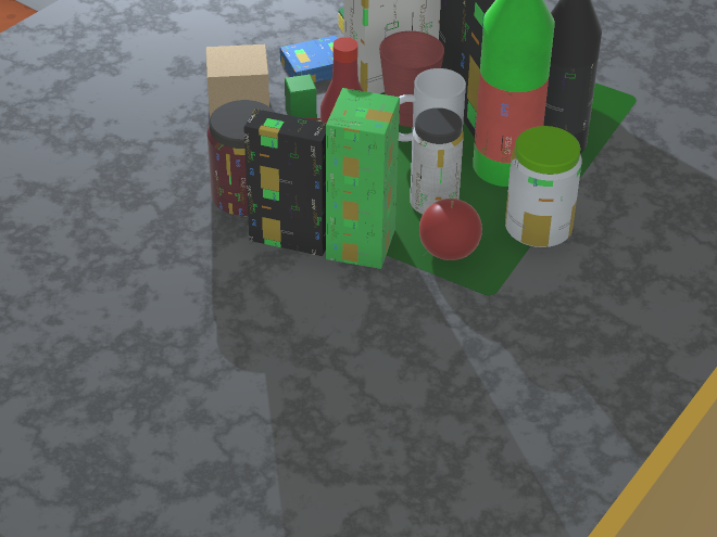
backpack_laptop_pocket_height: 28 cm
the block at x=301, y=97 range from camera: 198 cm.
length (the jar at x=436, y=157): 12 cm.
